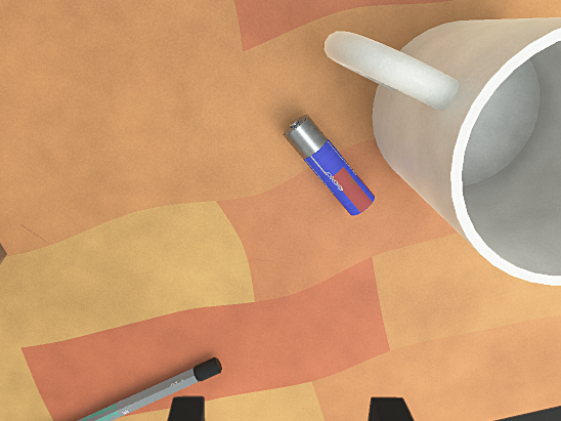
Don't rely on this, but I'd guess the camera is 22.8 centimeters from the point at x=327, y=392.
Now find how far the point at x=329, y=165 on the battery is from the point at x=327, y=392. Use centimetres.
13.3 centimeters
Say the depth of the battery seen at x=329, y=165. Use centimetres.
23.3 centimeters
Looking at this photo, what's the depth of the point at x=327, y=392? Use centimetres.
29.1 centimeters
